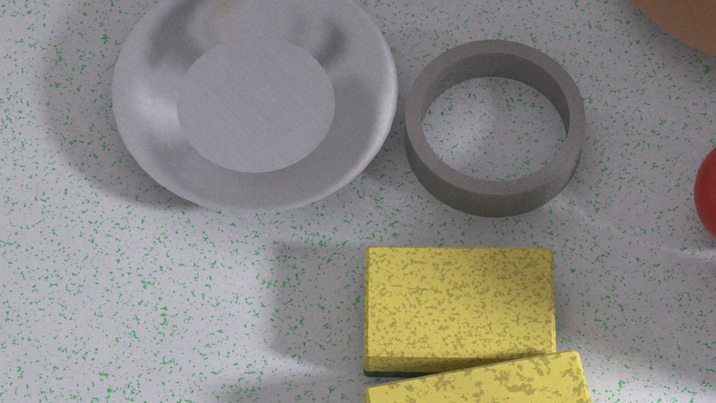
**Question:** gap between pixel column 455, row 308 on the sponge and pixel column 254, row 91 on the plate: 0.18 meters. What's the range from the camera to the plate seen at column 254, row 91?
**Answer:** That's 1.47 meters.

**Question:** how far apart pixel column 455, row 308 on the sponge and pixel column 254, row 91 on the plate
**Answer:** Straight line: 0.18 meters.

